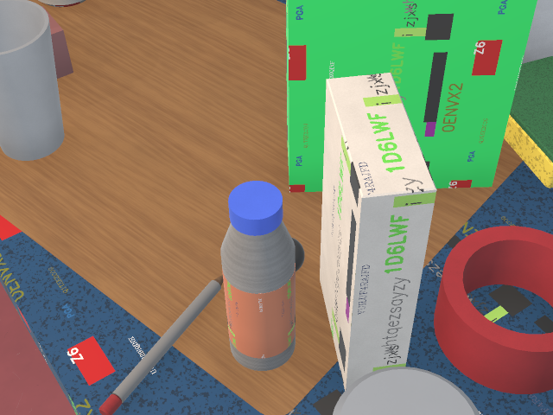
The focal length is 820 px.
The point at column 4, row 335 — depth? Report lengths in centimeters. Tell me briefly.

158 cm from the camera.

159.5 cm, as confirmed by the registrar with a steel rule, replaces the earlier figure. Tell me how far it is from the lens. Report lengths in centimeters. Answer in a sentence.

It's 159.5 cm away.

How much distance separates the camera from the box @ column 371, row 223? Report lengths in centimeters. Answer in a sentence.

That's 41.5 cm.

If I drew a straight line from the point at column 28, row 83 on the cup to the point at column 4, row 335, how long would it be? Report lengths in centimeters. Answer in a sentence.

It comes to 108 cm.

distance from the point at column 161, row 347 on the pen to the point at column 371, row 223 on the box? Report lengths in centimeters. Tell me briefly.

20.1 cm

